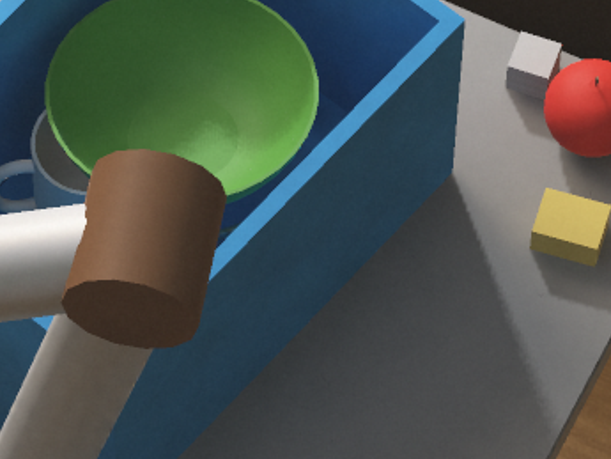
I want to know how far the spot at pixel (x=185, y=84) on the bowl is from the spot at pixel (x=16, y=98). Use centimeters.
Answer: 12 centimeters.
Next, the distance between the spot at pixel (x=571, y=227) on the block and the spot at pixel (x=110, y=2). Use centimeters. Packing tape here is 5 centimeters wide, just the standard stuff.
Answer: 38 centimeters.
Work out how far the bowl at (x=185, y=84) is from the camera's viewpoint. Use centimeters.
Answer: 380 centimeters.
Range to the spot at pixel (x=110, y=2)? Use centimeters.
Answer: 377 centimeters.
